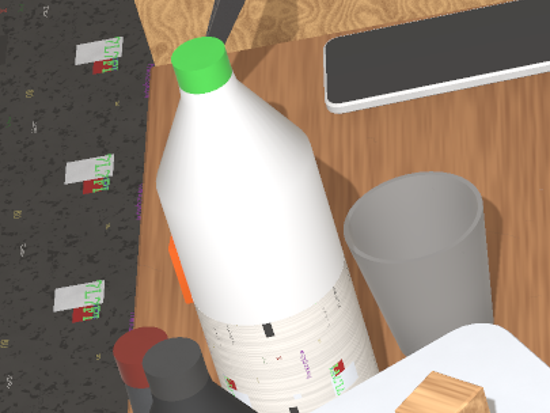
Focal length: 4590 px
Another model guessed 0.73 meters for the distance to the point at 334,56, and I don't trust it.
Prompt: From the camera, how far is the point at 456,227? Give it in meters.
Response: 2.72 meters

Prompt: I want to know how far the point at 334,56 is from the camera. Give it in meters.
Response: 2.97 meters

